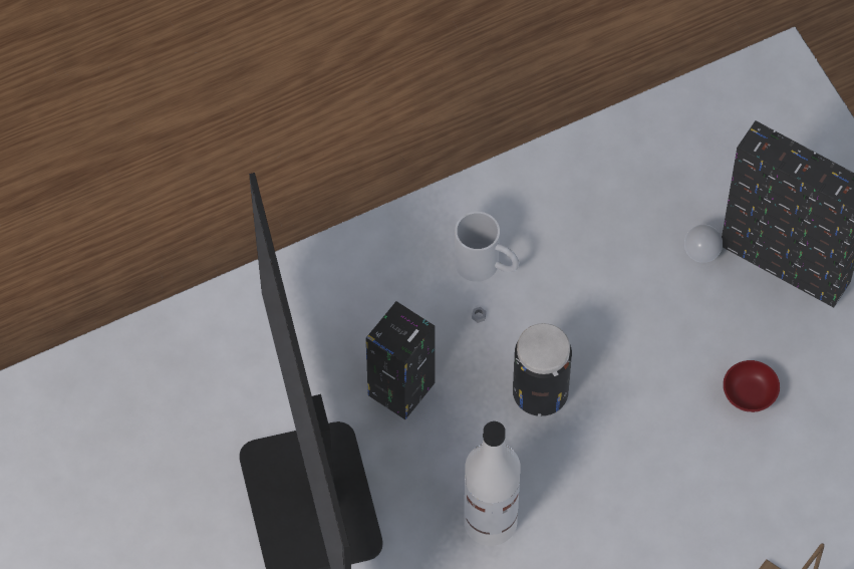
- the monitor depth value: 4.49 m
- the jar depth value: 4.41 m
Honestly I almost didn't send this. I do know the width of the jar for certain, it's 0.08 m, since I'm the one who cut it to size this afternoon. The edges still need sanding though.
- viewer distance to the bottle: 4.4 m
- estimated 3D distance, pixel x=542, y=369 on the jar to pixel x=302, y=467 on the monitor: 0.39 m
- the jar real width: 0.08 m
